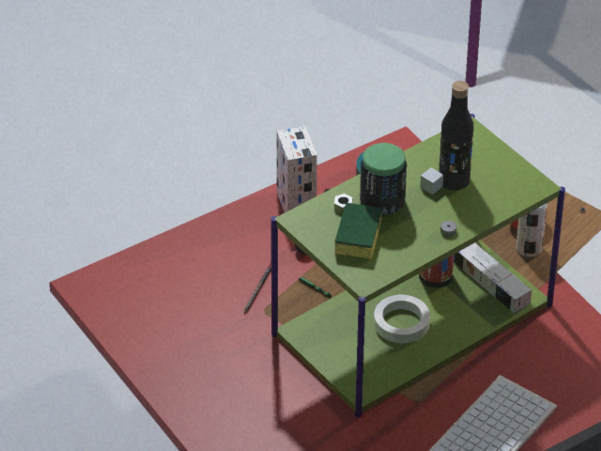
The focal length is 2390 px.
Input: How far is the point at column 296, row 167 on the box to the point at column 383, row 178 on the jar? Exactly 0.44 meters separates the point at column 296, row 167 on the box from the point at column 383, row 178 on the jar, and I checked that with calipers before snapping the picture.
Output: 0.44 meters
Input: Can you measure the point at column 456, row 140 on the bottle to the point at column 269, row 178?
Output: about 1.51 meters
